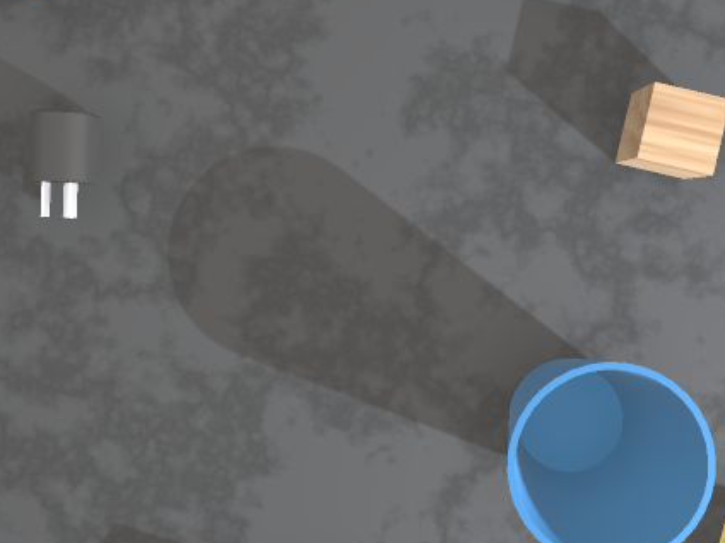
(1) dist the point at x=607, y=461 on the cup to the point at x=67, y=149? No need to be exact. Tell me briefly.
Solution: ~29 cm
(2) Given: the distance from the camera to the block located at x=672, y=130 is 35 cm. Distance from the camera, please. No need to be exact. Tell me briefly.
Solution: From what you told me, 35 cm.
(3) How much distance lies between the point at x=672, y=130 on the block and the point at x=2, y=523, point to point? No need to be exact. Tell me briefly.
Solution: Straight line: 37 cm.
